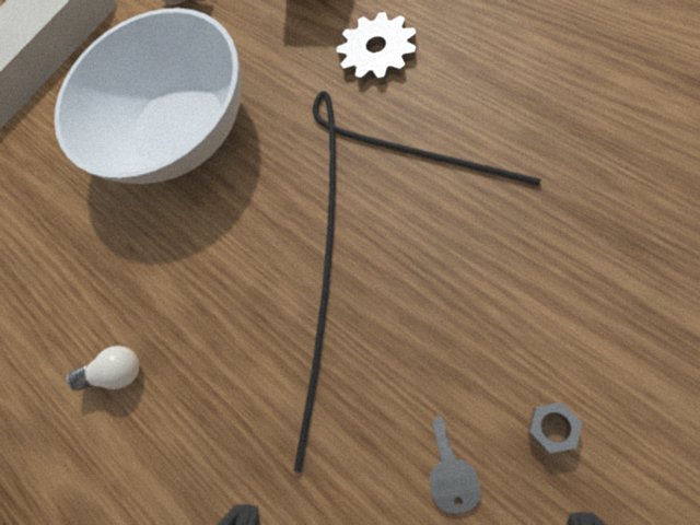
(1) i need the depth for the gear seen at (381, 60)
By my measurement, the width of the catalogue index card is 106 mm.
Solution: 306 mm
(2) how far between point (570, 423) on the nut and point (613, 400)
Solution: 26 mm
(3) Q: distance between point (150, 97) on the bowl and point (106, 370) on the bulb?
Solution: 185 mm
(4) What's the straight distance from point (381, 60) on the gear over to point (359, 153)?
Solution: 61 mm
